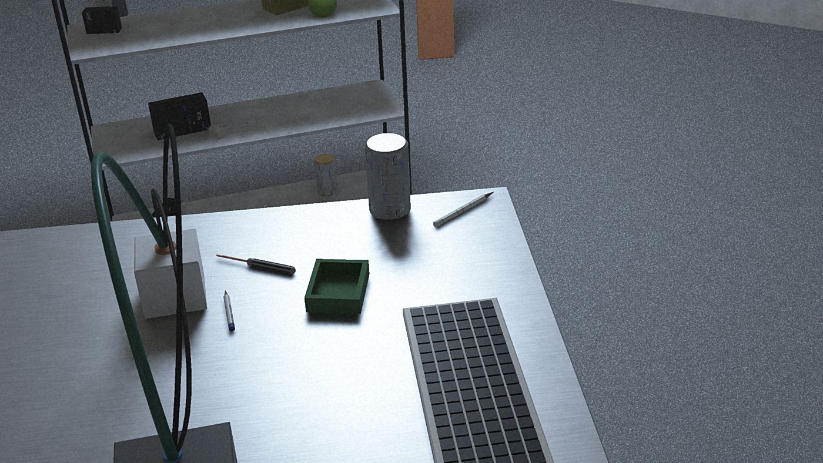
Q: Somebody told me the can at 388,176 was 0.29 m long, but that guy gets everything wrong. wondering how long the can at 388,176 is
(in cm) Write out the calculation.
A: Depth: about 155.7 cm
Edges: (385, 133), (389, 219)
Apparent size = sqrt((389 - 385)^2 + (219 - 133)^2) = 86 px
Focal length: about 1020 px
True size = depth * apparent size / focal length = 155.7 * 86 / 1020 = 13.1 cm
